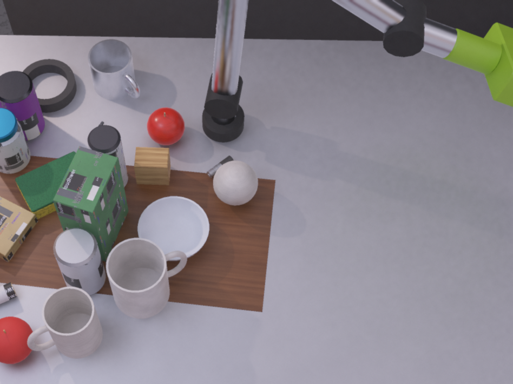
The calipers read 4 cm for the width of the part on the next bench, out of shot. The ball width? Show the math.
Distance from the camera ≈ 139.1 cm
Endpoints: (213, 182), (257, 182)
Span in pixels = 257 - 213 = 44 px
Focal length ≈ 850 px
Actual span = distance from the camera · span in pixels / focal length = 139.1 · 44 / 850 = 7.2 cm
